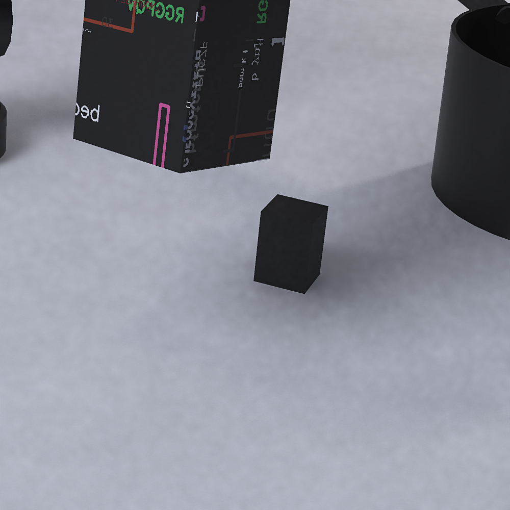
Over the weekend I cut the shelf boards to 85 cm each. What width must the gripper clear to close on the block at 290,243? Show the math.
Depth ≈ 86.6 cm
Edges: (258, 239), (322, 248)
Apparent size = sqrt((322 - 258)^2 + (248 - 239)^2) = 65 px
Focal length ≈ 1430 px
Actual size = depth * apparent size / focal length = 86.6 * 65 / 1430 = 3.9 cm
